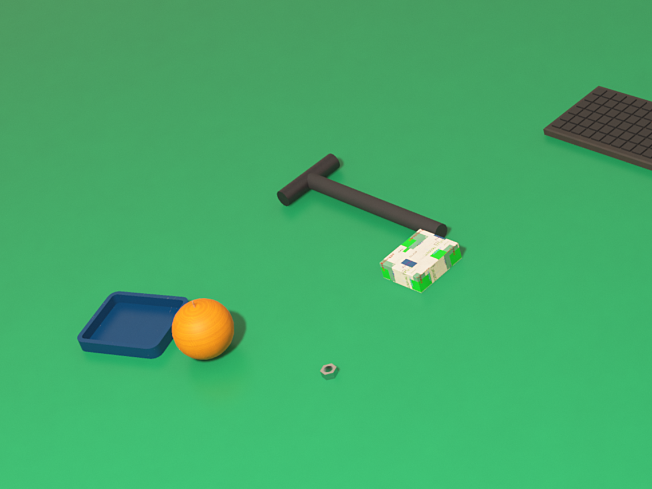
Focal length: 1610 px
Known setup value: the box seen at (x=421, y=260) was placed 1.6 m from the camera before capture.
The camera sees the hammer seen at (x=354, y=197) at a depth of 1.73 m.
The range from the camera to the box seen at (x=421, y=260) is 1.6 m.
